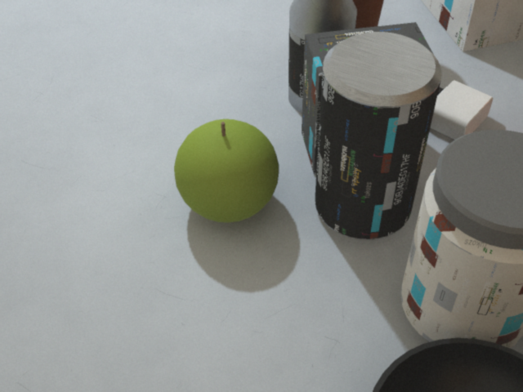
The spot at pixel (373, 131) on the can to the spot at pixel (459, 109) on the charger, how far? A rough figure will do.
16 cm
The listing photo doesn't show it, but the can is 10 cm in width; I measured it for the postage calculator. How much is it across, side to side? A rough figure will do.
10 cm
